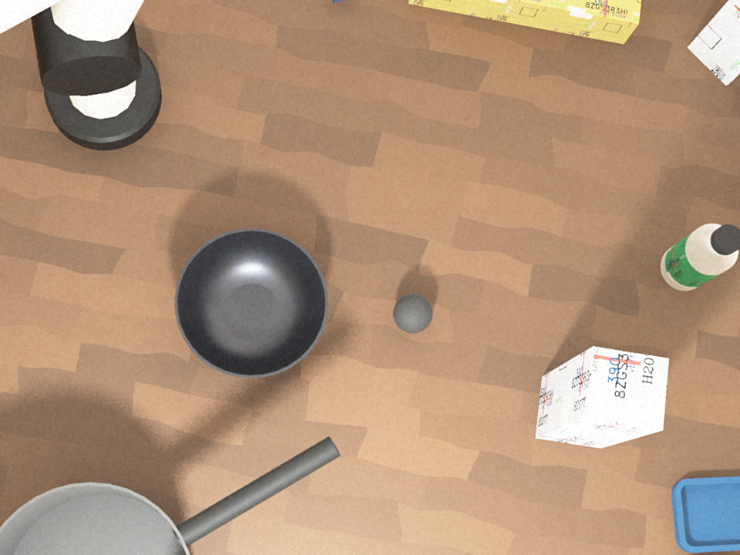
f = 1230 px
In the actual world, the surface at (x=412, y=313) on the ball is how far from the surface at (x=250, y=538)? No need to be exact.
About 29 centimeters.

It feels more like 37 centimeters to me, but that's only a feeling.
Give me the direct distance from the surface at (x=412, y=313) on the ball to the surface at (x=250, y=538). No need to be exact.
About 29 centimeters.

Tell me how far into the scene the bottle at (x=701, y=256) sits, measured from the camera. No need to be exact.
About 128 centimeters.

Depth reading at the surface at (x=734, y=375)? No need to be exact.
About 136 centimeters.

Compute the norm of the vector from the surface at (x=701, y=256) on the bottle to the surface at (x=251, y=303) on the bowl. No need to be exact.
About 48 centimeters.

